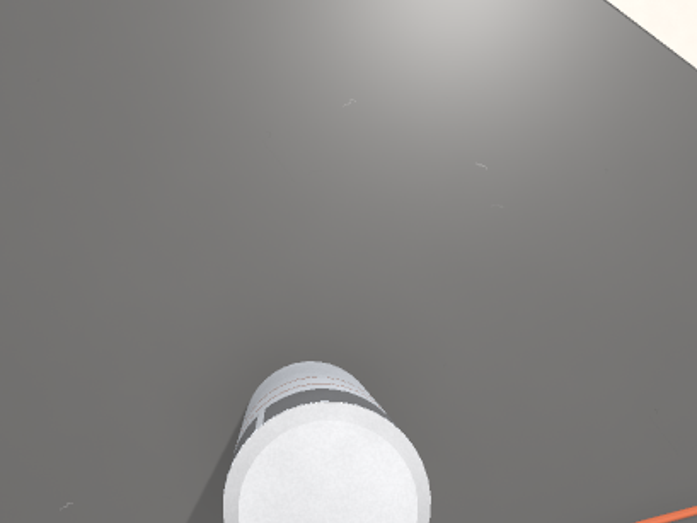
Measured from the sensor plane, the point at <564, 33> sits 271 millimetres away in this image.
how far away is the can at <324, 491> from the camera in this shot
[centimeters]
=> 15.8 centimetres
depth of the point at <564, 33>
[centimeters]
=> 27.1 centimetres
